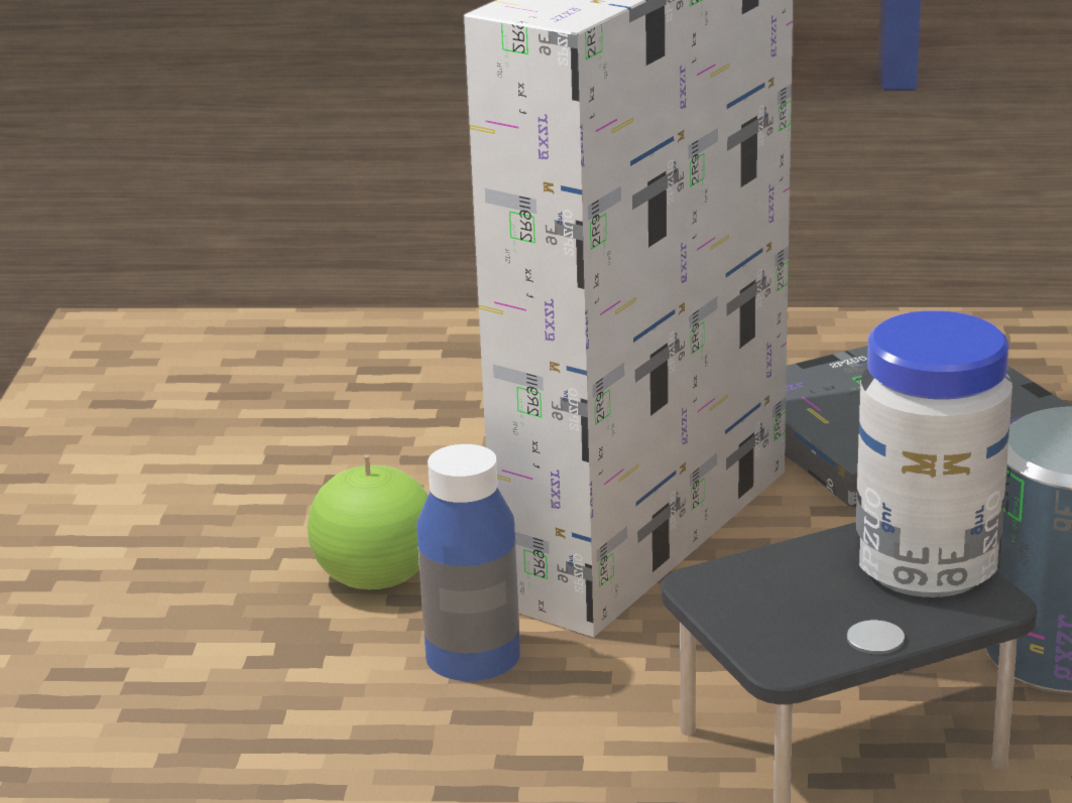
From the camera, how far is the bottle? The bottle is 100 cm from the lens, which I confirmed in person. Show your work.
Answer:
Depth: about 100.0 cm (from the question)
No estimate is needed, so the answer is 100.0 cm.
